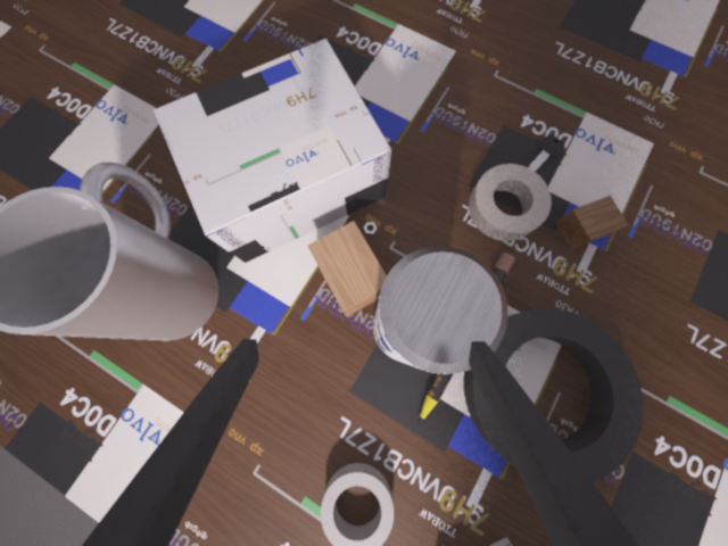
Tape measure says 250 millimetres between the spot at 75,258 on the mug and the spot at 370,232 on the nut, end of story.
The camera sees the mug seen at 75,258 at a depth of 266 millimetres.
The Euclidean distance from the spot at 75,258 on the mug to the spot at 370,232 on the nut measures 250 millimetres.
